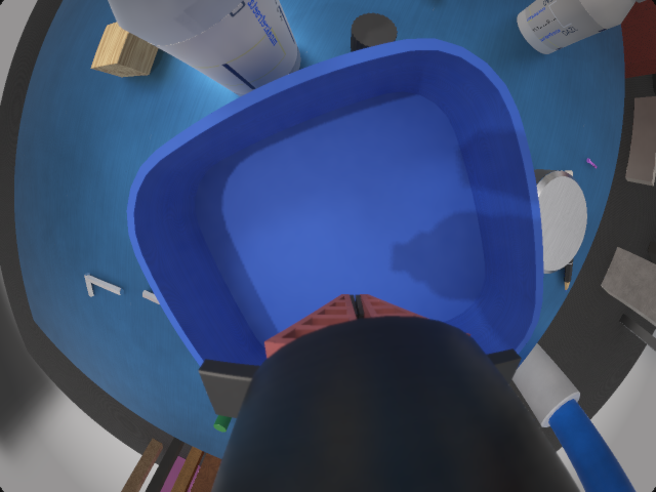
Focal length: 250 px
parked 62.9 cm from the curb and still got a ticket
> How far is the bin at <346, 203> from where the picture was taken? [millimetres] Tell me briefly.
Looks like 178 millimeters.
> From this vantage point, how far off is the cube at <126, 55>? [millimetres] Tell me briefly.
Its depth is about 117 millimeters.
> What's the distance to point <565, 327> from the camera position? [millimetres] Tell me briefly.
The depth is 1084 millimeters.
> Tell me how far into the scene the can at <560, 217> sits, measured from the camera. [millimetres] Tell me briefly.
137 millimeters or so.
